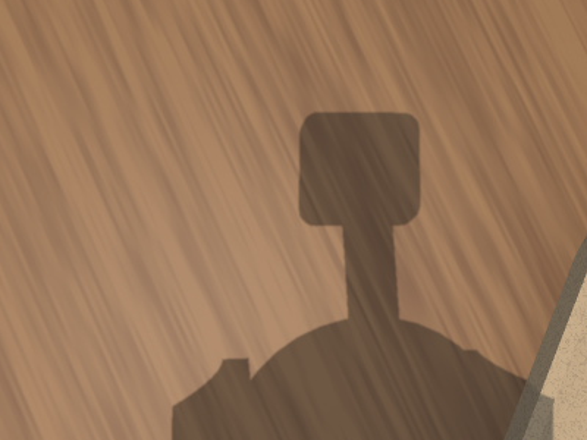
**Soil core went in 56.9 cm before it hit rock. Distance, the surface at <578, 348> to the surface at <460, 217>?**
5.8 cm.

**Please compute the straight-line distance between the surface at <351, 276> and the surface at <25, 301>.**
10.1 cm.

